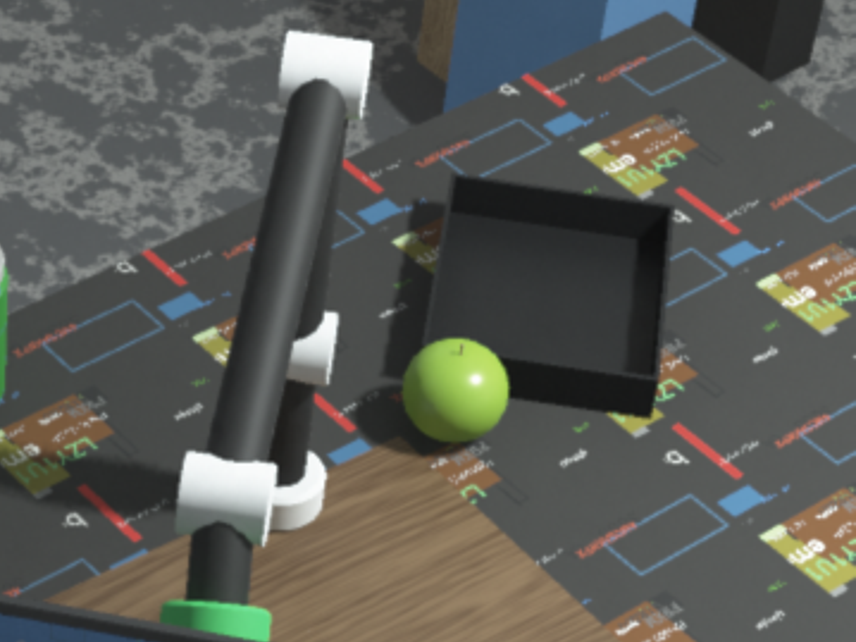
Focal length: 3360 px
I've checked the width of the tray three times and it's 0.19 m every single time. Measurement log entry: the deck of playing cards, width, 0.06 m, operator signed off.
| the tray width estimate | 0.19 m |
